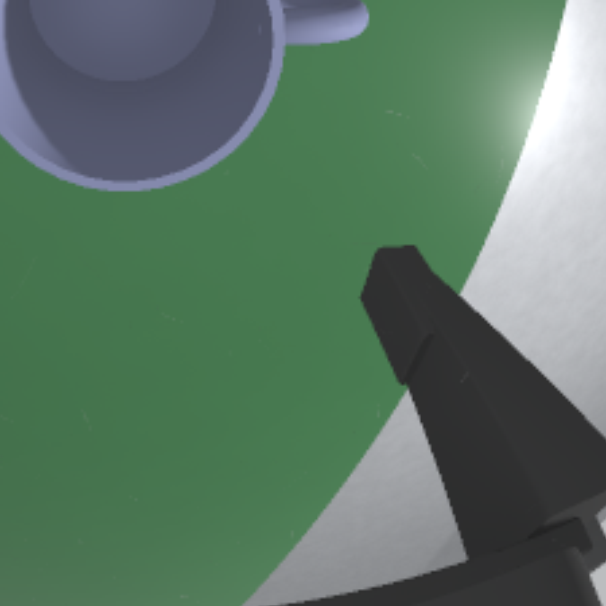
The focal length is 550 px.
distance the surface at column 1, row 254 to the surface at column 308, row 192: 14.9 cm
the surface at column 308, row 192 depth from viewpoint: 25.3 cm
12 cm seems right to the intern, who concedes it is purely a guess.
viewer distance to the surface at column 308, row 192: 25.3 cm
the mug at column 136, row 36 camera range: 17.7 cm
